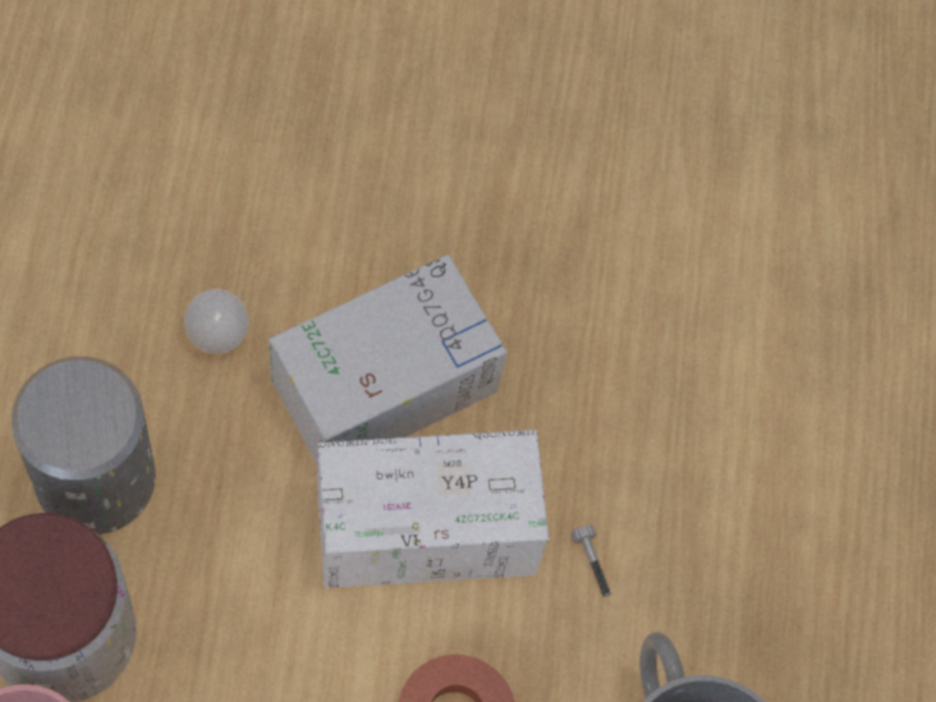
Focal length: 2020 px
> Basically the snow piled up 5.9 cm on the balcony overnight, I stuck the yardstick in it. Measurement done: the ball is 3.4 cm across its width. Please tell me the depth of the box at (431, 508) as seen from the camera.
around 101.9 cm
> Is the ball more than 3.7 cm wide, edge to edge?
no
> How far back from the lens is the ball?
around 109.1 cm
